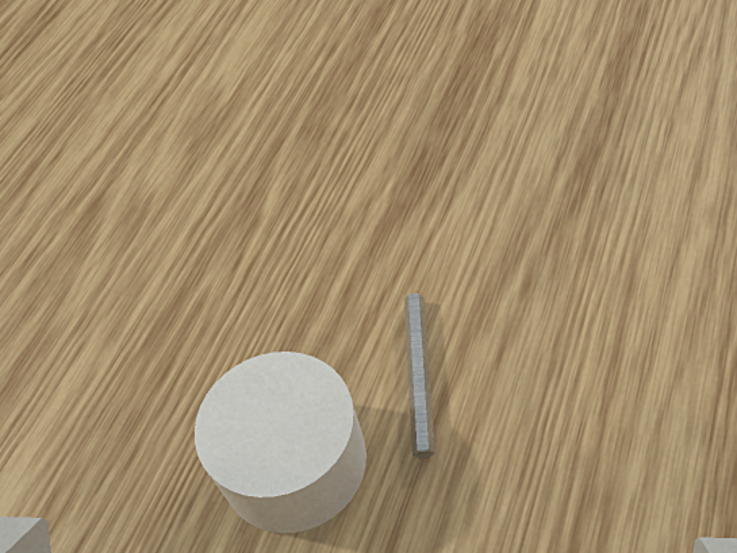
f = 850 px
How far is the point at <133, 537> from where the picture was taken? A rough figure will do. Around 22 cm.
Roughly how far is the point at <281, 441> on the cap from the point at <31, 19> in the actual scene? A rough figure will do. approx 23 cm
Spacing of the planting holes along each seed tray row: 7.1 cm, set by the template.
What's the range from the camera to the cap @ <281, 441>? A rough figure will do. Around 20 cm.
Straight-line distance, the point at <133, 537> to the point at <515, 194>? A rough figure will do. roughly 15 cm
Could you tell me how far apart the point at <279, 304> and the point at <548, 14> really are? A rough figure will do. 16 cm
